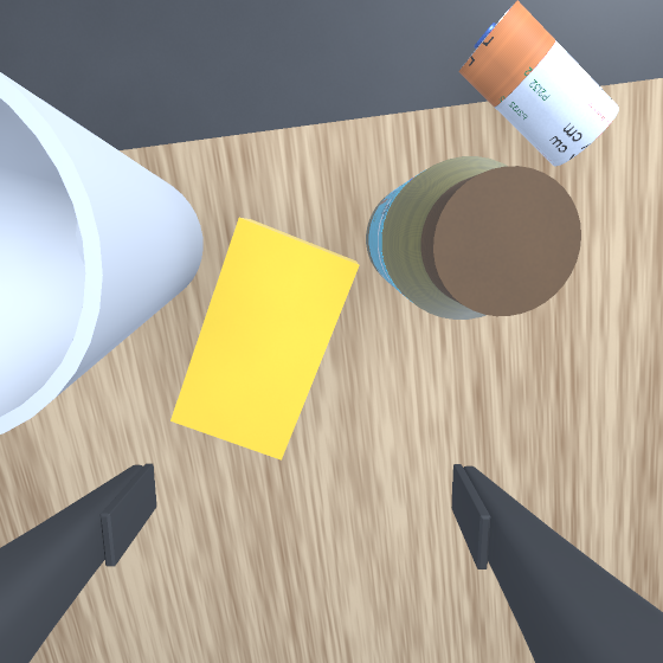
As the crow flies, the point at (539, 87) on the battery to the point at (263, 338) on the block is 12.6 centimeters.
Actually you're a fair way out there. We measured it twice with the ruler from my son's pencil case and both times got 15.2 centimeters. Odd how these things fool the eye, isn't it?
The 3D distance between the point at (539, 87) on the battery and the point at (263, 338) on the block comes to 15.2 centimeters.
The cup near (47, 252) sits 19.7 centimeters from the camera.
